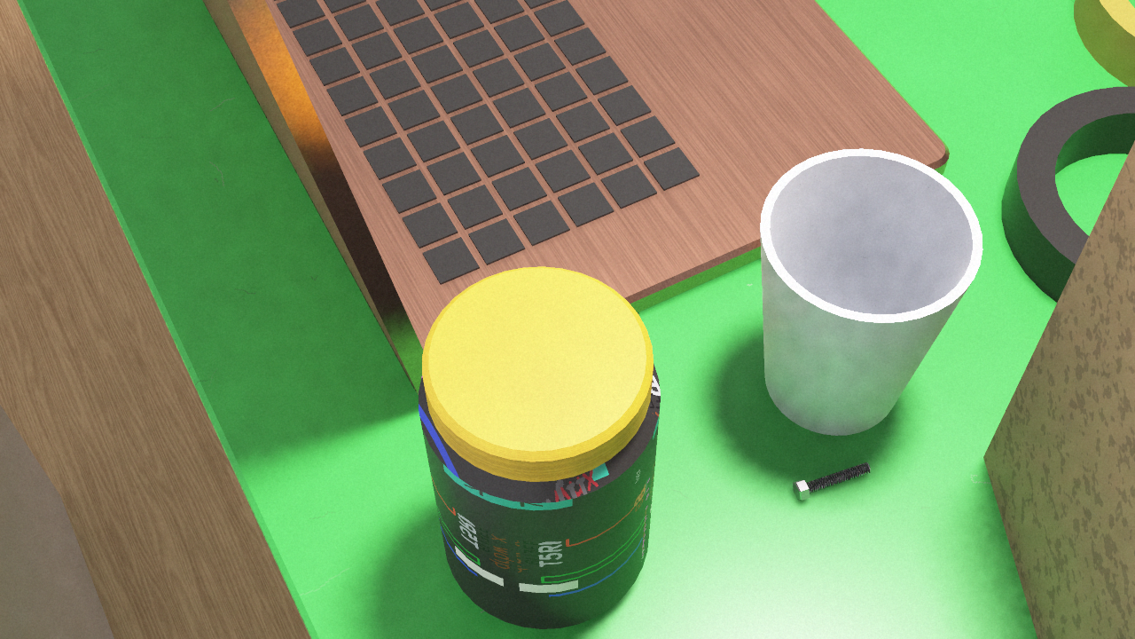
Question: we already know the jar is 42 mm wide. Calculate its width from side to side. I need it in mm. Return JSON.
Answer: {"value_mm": 42}

